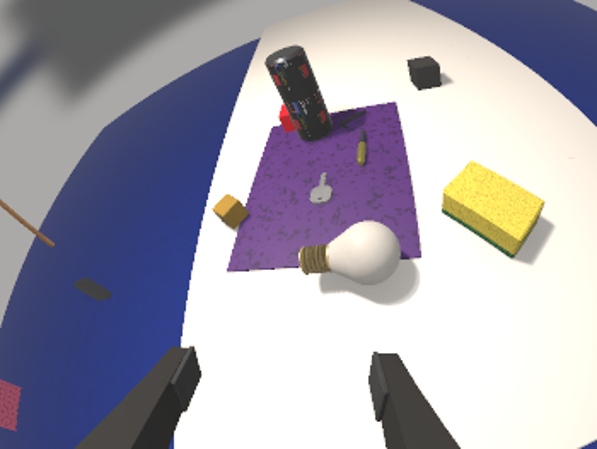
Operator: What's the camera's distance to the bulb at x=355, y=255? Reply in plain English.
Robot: Somewhere near 0.219 m.
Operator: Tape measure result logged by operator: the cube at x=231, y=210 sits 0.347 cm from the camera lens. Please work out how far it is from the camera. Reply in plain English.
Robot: I think there's been a mix-up: it looks like 0.347 m, not 0.347 cm.
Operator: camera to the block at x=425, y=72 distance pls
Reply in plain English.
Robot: I'd estimate 0.39 m.
